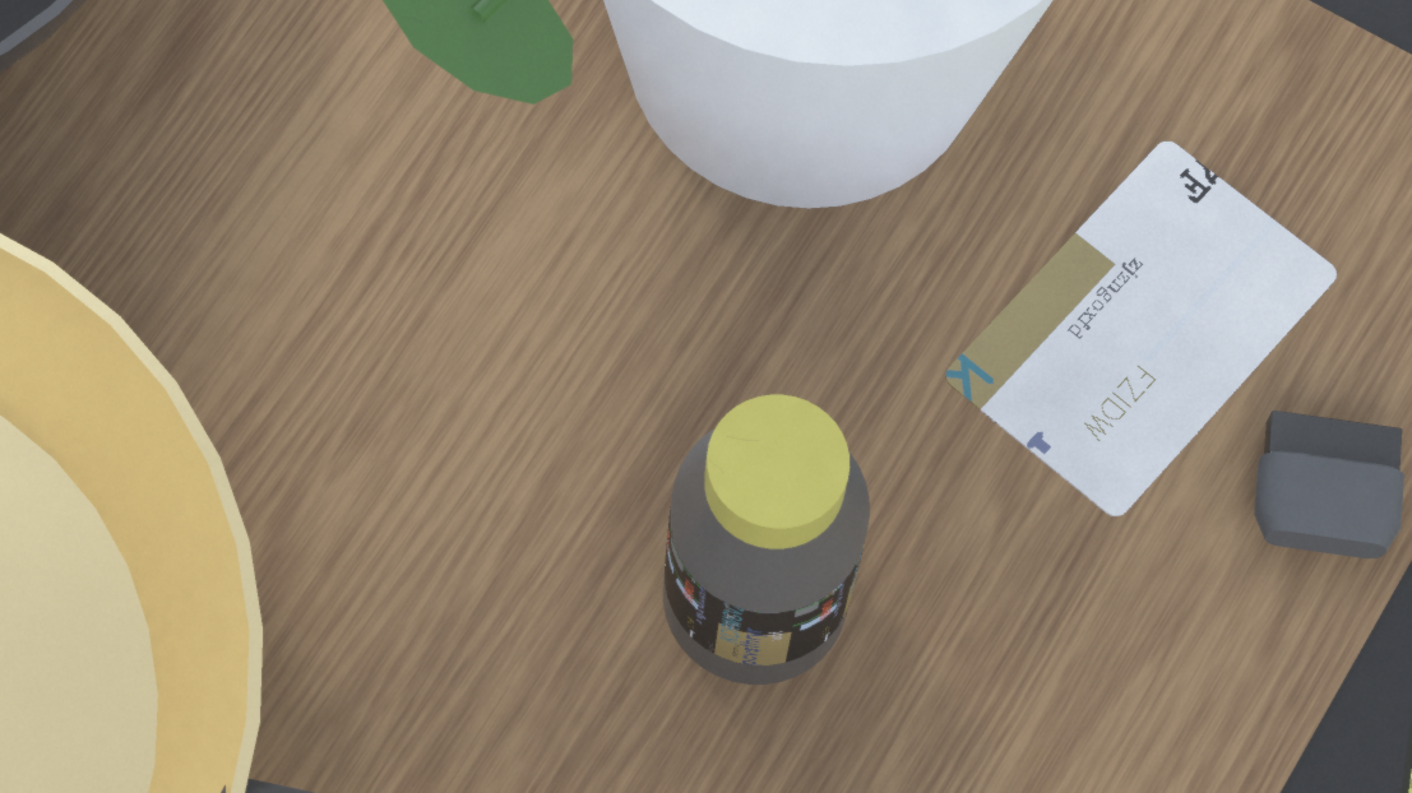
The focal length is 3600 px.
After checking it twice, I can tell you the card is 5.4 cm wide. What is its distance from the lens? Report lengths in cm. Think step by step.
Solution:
Actual span: about 5.4 cm (your figure)
Opposite edges: (1059, 251), (1225, 401)
Apparent span = sqrt((1225 - 1059)^2 + (401 - 251)^2) = 224 px
Depth = focal length * actual span / apparent span = 3600 * 5.4 / 224 = 86.8 cm
